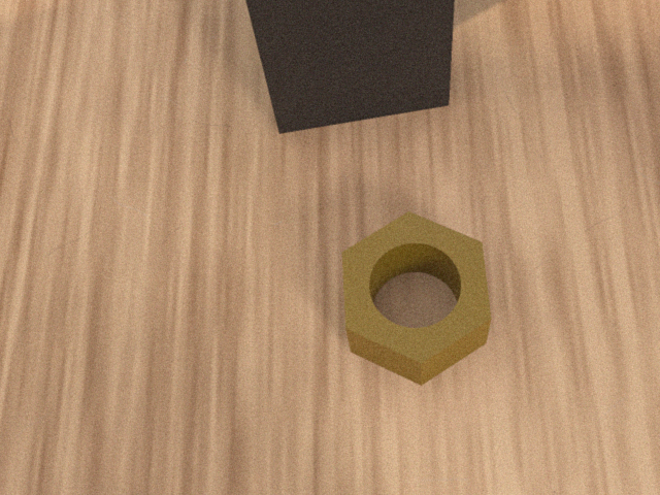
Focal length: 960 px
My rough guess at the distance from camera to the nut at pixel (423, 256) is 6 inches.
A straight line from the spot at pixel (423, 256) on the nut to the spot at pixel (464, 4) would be 3.9 inches long.
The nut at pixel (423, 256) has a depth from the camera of 10.6 inches.
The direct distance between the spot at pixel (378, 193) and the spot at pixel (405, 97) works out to 1.2 inches.
